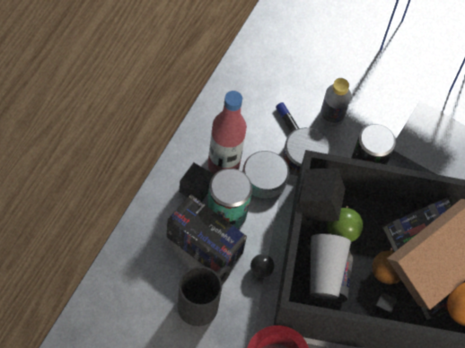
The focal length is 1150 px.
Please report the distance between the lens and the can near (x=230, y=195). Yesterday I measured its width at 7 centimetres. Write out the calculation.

Actual size ≈ 7.0 cm (as stated)
Edge pixels: (208, 192), (249, 201)
Size in pixels = √((249 - 208)² + (201 - 192)²) = 42 px
Depth = focal length · actual size / size in pixels = 1150 · 7.0 / 42 = 191.7 cm
